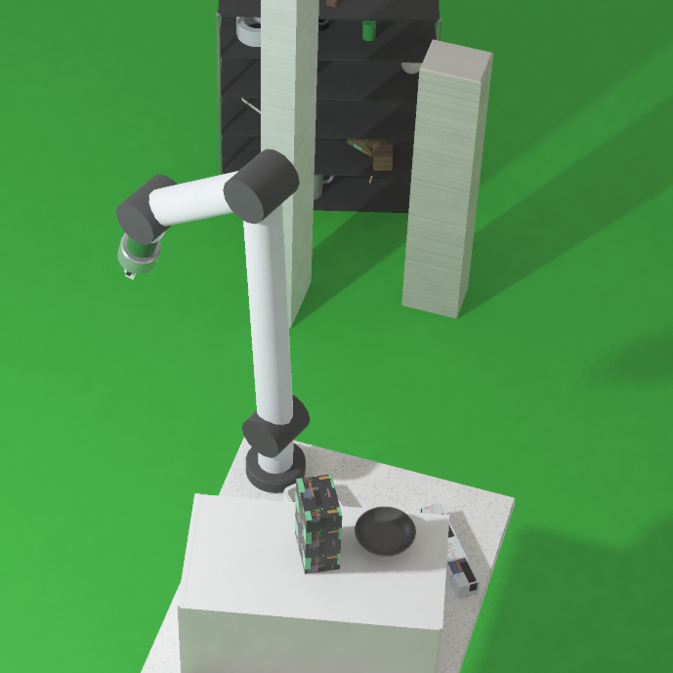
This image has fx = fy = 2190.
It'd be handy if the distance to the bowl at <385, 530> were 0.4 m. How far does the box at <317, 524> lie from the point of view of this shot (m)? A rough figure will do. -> 3.9 m
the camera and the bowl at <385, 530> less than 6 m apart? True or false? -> true
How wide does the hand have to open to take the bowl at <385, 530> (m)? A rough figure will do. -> 0.1 m
